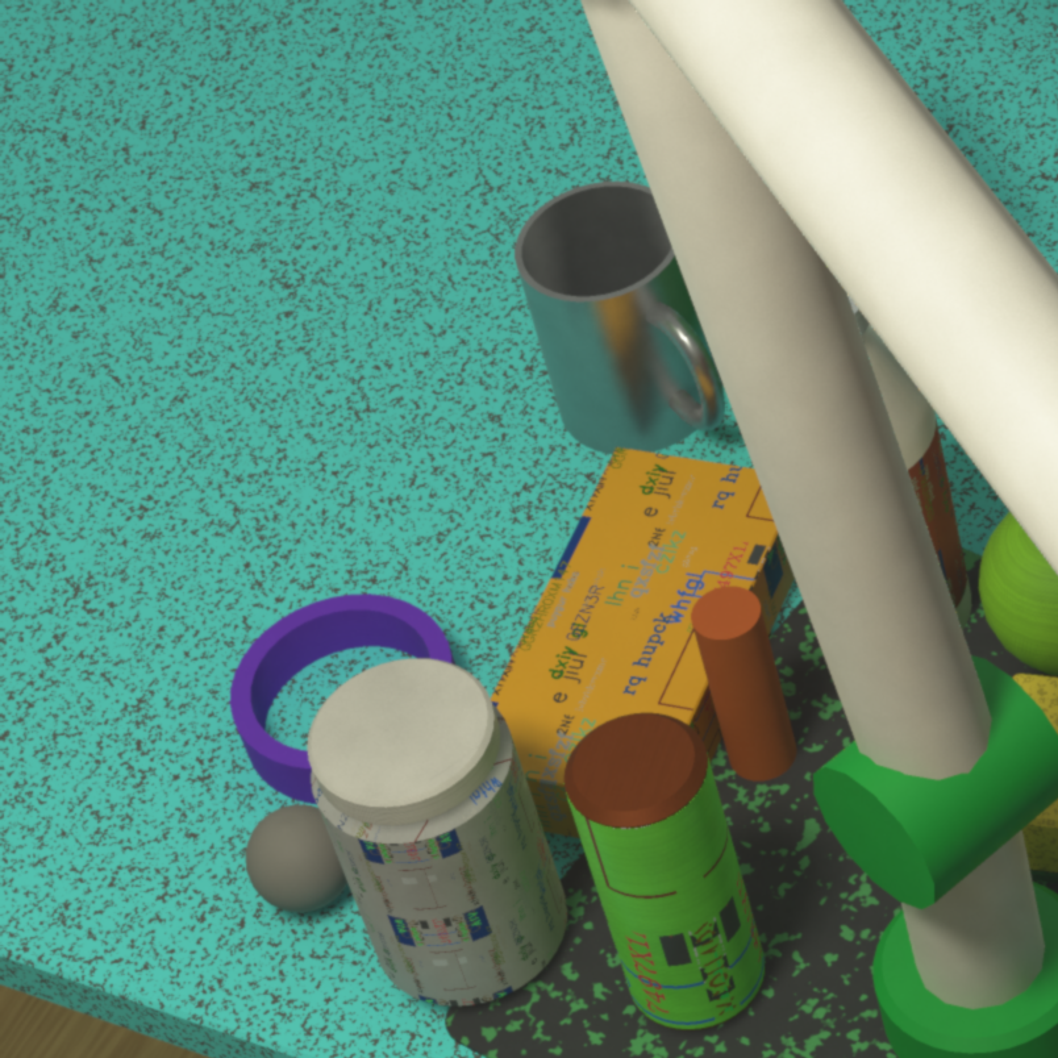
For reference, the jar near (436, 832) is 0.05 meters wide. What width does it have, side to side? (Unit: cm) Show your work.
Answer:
True span ≈ 5.0 cm (given)
So the width is 5.0 cm.
